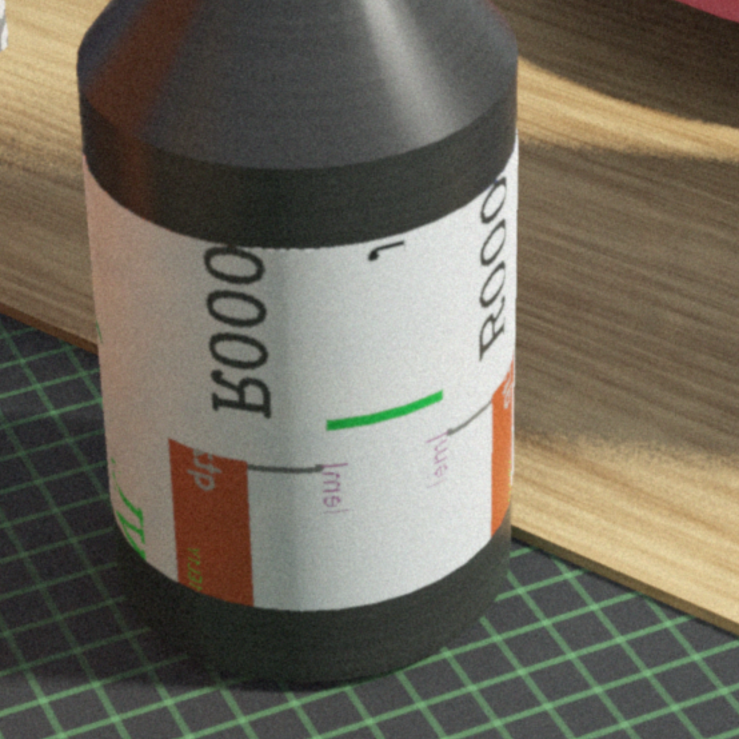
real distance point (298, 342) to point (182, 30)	0.05 meters
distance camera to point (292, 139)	0.41 meters
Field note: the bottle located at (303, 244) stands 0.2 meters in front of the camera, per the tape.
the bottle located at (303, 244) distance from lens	0.2 meters
